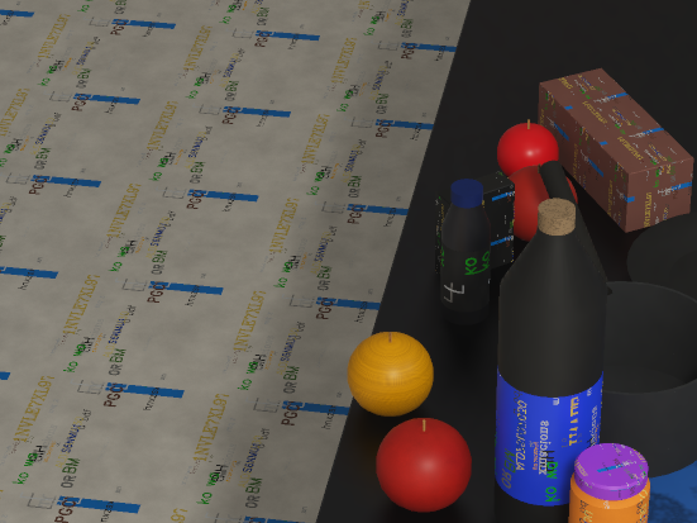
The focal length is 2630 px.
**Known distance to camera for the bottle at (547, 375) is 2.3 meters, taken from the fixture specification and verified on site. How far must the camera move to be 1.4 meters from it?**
That comes to 0.9 meters.

